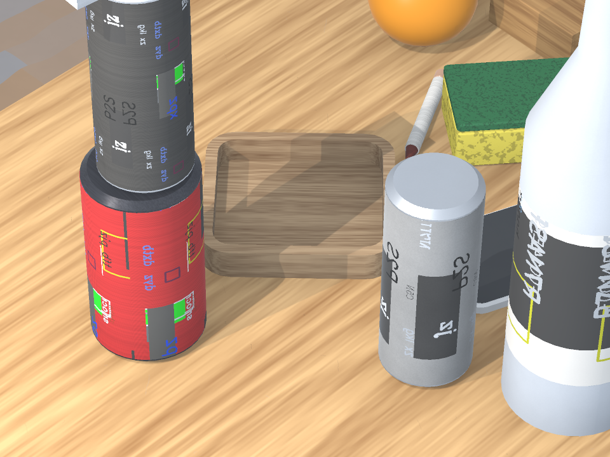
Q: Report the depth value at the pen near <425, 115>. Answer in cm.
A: approx. 146.1 centimetres
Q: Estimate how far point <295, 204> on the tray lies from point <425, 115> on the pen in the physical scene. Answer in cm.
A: approx. 11.1 centimetres
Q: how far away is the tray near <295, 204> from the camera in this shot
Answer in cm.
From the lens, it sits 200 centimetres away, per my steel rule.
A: 200 centimetres
